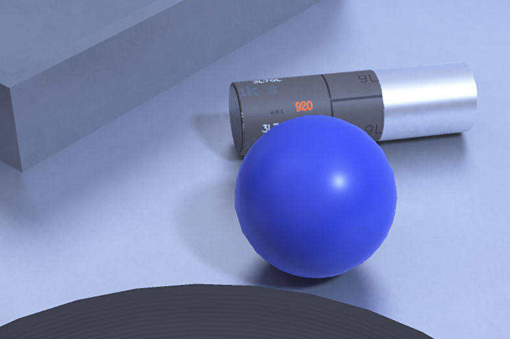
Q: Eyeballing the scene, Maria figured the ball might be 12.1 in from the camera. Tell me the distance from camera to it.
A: Looks like 9.8 in.
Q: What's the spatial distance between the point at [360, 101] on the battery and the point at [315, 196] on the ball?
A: Approximately 2.7 in.
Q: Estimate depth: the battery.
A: It's roughly 12.2 in from the lens.
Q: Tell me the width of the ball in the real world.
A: Roughly 1.5 in.
